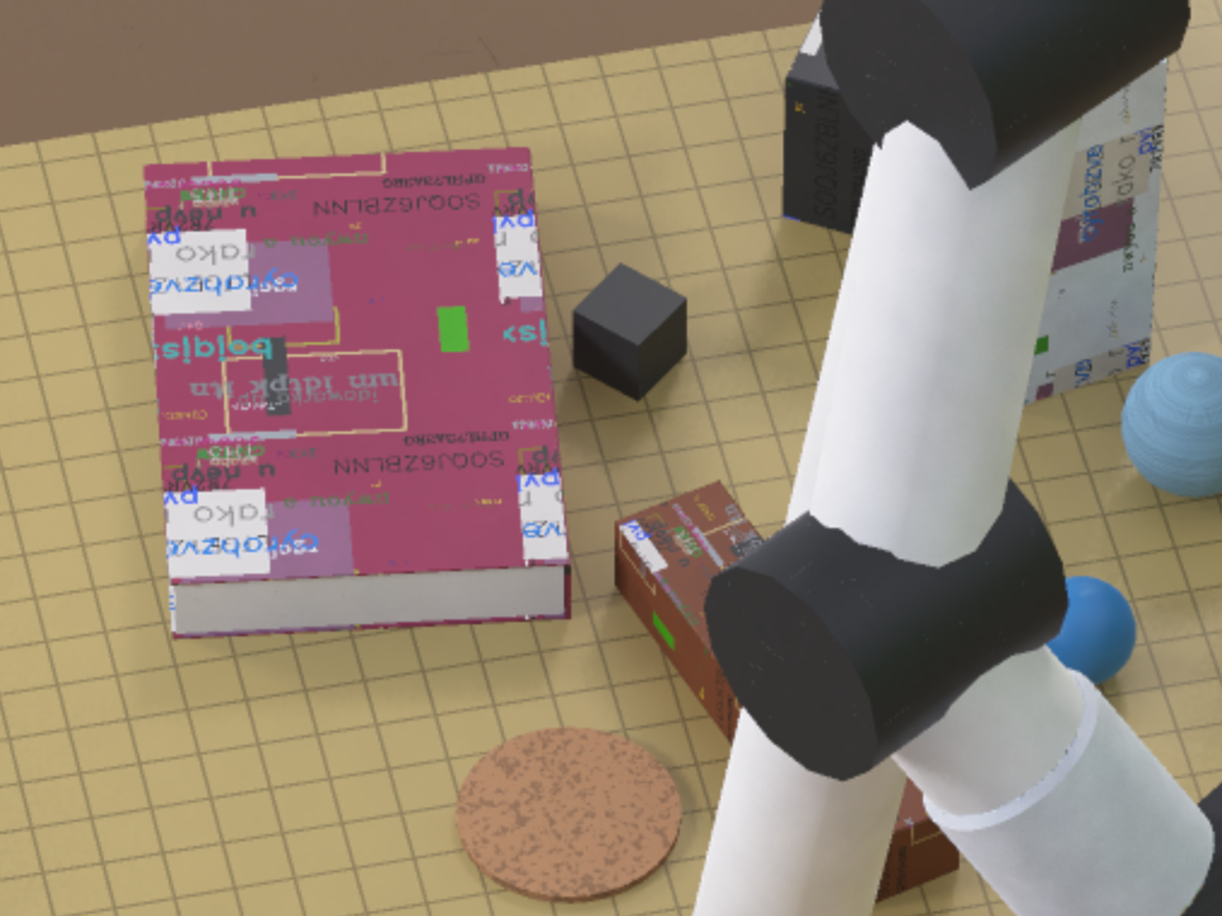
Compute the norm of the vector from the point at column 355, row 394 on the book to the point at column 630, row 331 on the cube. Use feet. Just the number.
0.4
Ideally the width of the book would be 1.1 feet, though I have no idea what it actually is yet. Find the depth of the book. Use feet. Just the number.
13.7
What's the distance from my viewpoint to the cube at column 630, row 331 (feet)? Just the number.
13.8
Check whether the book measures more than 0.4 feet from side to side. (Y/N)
Y
